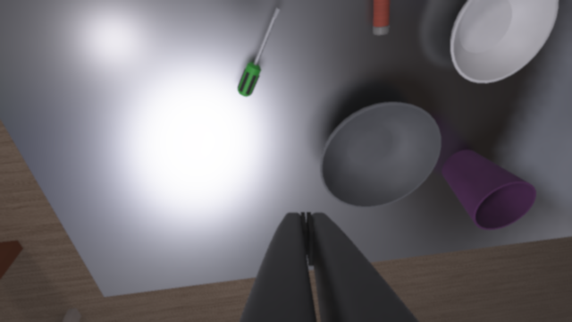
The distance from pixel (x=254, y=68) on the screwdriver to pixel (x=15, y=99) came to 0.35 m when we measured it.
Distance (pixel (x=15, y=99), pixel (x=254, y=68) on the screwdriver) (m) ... 0.35
